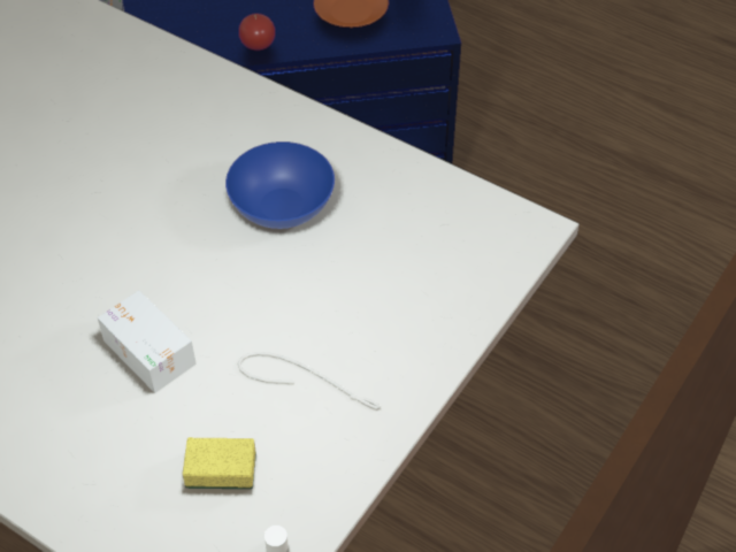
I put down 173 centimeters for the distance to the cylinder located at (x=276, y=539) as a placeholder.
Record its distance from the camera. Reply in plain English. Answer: The depth of the cylinder located at (x=276, y=539) is 153 centimeters.
